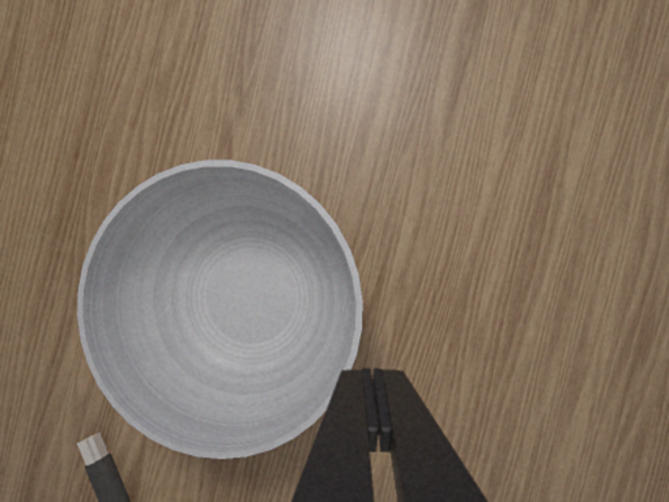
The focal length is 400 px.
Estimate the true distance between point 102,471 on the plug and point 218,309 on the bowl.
It comes to 12.5 cm.
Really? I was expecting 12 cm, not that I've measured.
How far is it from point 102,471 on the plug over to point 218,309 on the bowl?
Estimated: 12.5 cm.
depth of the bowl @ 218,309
It's about 25.2 cm away.
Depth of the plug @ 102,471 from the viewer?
Its depth is about 25.3 cm.
